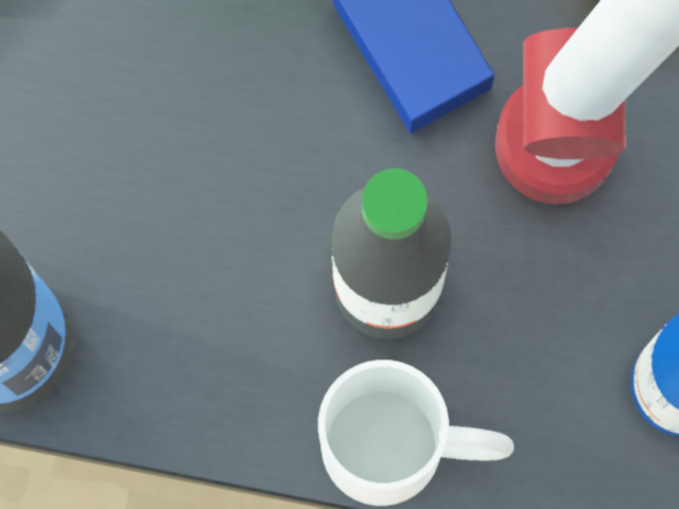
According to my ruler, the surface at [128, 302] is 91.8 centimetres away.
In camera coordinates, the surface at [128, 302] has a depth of 91.8 centimetres.
